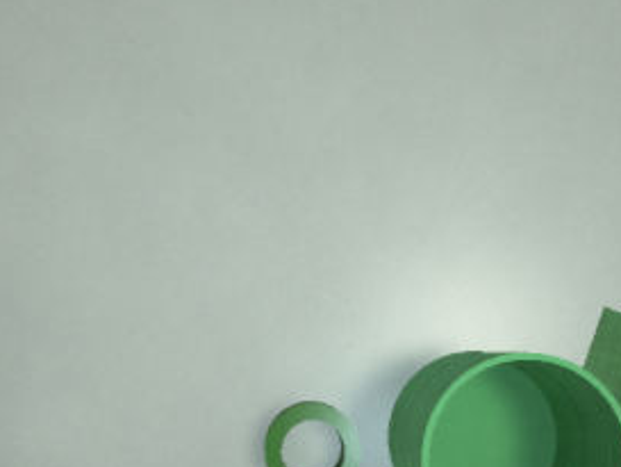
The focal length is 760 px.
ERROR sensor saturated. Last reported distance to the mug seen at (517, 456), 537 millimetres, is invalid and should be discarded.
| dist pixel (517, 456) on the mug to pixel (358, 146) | 184 millimetres |
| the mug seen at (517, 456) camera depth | 395 millimetres |
